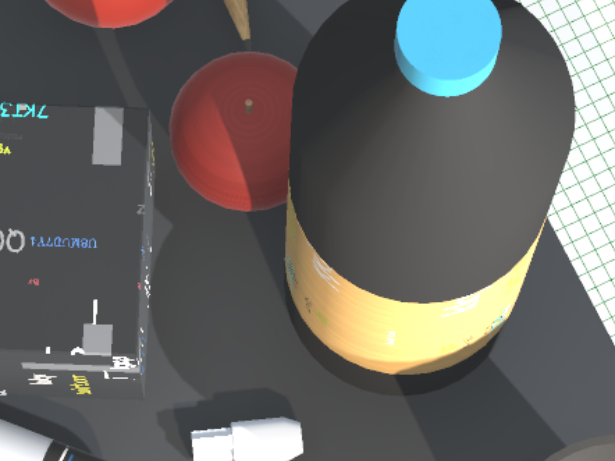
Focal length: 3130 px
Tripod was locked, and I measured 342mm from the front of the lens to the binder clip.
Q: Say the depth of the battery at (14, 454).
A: That's 1155mm.
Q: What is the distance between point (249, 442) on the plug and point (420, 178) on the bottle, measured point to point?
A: Around 255mm, point to point.
